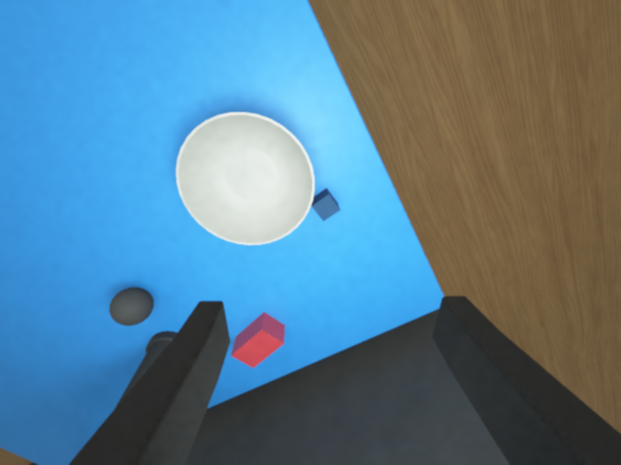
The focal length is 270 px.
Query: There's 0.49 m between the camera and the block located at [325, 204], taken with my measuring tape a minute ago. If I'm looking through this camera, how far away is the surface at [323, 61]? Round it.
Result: 0.42 m.
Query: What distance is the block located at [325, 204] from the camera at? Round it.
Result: 0.49 m.
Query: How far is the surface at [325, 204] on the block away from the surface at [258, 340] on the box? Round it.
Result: 0.34 m.
